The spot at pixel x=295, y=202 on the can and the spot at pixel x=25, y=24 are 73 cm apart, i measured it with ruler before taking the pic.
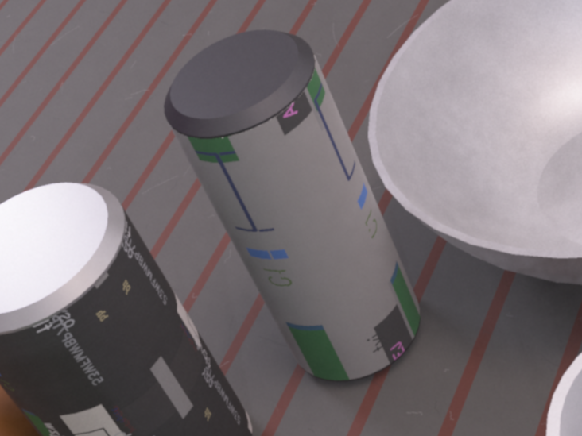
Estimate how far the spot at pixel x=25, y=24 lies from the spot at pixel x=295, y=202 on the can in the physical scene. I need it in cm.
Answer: 73
